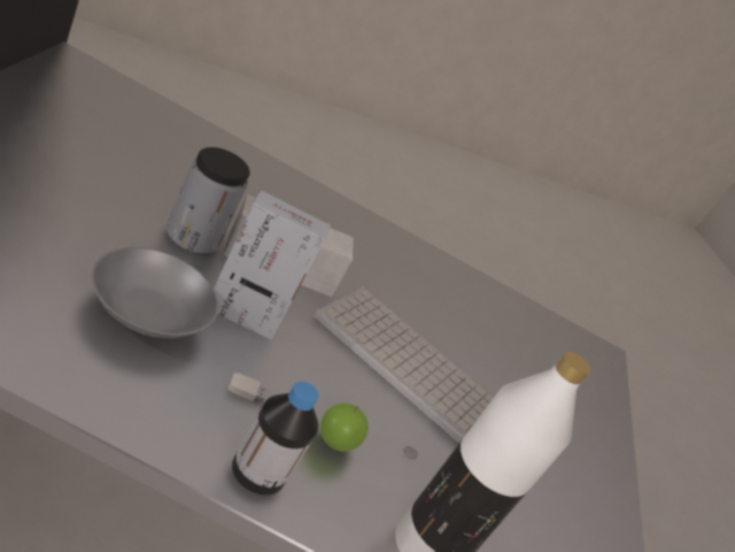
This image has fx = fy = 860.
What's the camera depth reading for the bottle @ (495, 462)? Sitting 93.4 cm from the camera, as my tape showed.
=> 93.4 cm
